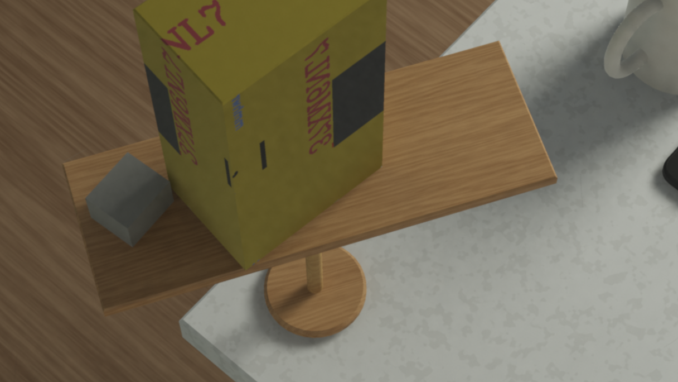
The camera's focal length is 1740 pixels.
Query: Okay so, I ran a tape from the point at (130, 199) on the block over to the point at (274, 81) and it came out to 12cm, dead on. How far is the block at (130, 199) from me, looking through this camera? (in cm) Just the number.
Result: 66.6
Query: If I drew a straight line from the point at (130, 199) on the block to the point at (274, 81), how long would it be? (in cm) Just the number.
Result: 12
